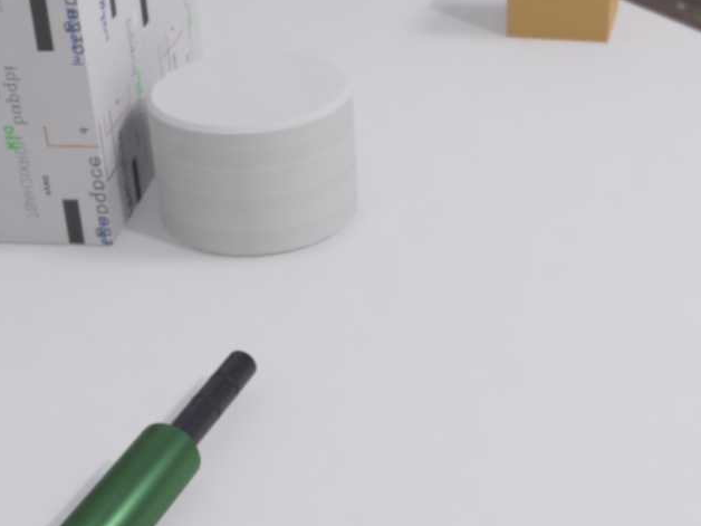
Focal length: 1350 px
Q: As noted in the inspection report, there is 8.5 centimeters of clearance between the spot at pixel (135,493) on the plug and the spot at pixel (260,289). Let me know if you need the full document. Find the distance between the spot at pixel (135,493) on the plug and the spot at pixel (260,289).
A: 8.5 centimeters
